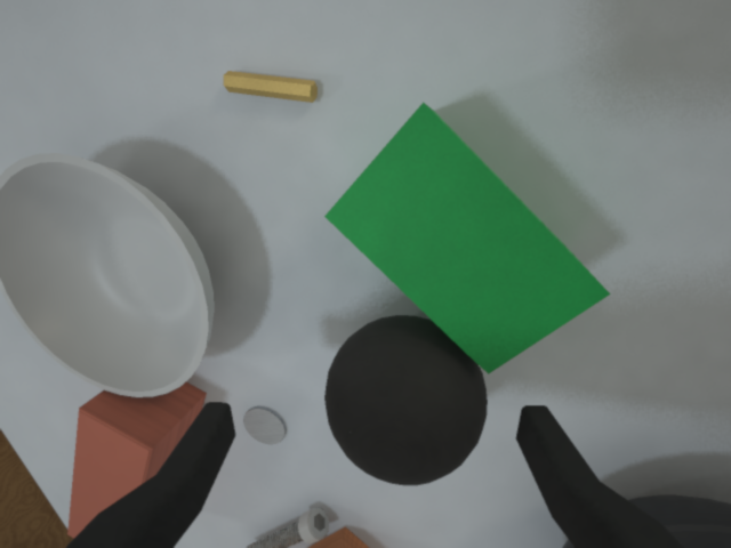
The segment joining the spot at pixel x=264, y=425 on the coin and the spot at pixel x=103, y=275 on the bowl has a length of 0.11 meters.
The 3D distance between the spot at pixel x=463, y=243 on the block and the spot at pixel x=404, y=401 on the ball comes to 0.047 meters.
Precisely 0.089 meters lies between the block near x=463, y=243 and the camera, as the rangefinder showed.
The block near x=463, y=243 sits 0.089 meters from the camera.
